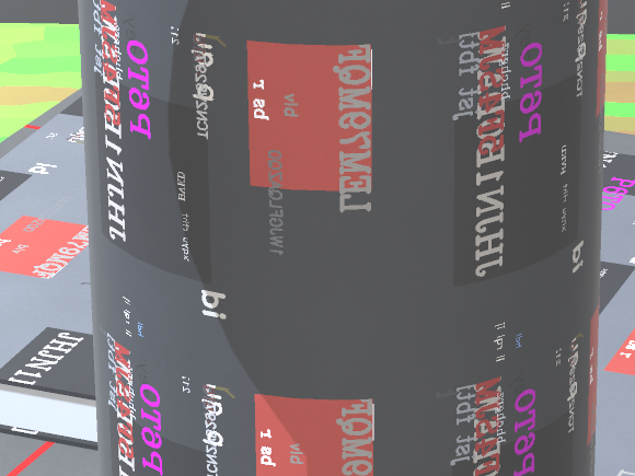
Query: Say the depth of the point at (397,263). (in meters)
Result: 0.437 metres
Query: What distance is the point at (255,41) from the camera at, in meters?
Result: 0.425 metres
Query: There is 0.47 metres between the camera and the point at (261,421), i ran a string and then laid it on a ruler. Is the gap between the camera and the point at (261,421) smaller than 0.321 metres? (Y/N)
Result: N
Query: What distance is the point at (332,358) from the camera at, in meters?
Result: 0.464 metres
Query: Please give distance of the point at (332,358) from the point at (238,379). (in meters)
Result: 0.015 metres
